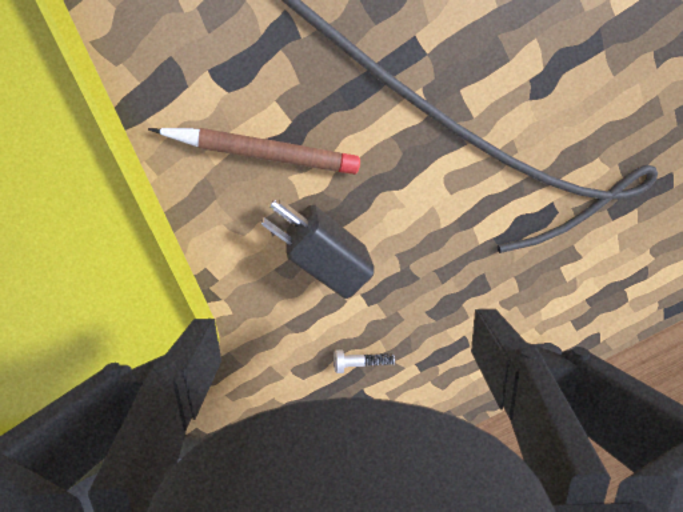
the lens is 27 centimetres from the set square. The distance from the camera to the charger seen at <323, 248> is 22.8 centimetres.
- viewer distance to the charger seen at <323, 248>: 22.8 centimetres
